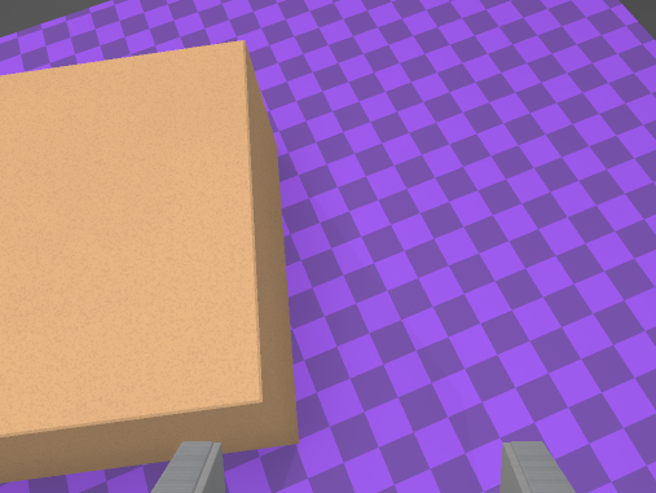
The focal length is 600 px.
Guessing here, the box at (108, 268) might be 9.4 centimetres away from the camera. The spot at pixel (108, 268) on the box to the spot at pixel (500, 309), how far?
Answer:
17.5 centimetres
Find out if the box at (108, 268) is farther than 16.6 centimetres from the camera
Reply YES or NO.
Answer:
YES
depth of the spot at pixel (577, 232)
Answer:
29.9 centimetres
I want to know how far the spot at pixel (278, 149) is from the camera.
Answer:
34.3 centimetres
